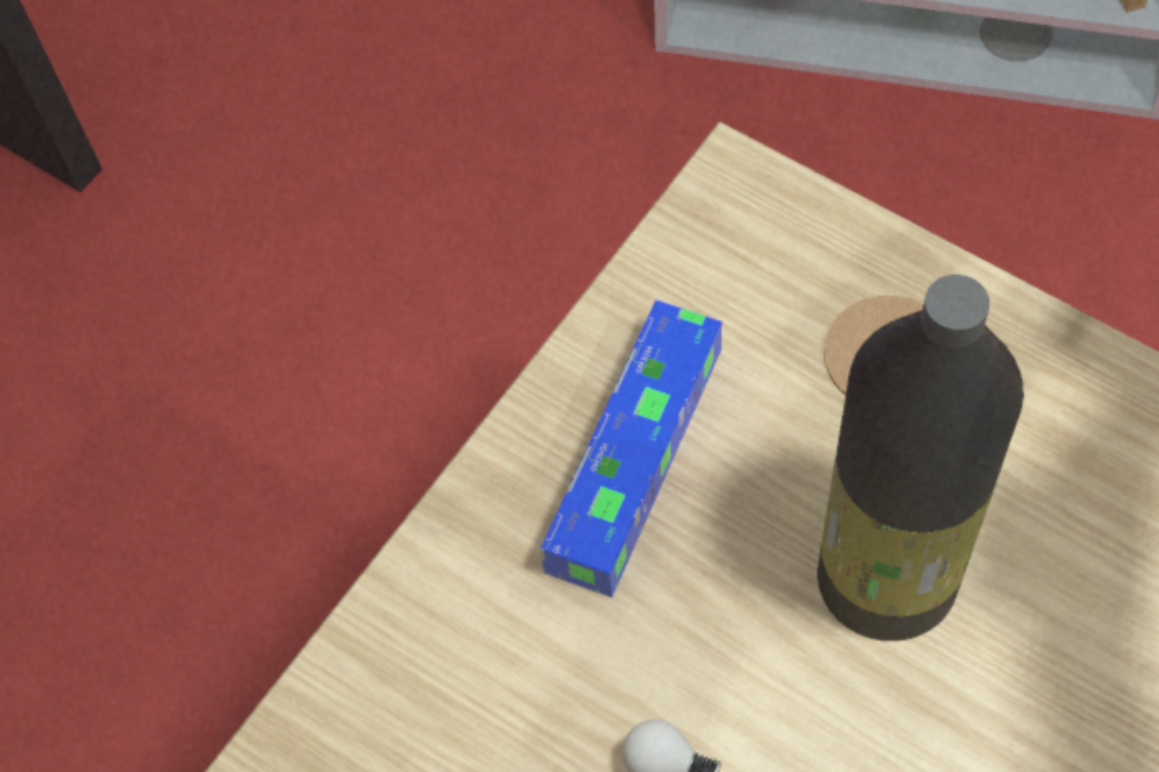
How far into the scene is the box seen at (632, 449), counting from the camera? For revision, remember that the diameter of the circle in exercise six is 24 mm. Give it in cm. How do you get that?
True span ≈ 5.1 cm
Edges: (595, 430), (669, 463)
Apparent span = √((669 - 595)² + (463 - 430)²) = 81 px
Focal length ≈ 1800 px
Distance from the camera = focal length × true span / apparent span = 1800 × 5.1 / 81 = 113.3 cm
